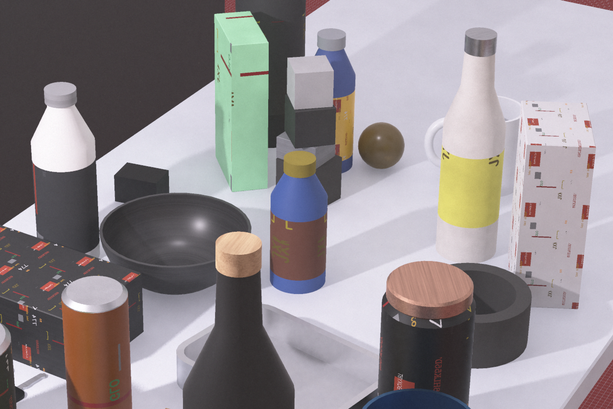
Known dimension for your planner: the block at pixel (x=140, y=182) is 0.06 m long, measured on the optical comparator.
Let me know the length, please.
0.06 m
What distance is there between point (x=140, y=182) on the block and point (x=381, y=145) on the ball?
0.28 m
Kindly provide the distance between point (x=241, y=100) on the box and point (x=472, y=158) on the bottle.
0.29 m
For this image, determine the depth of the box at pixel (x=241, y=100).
1.9 m
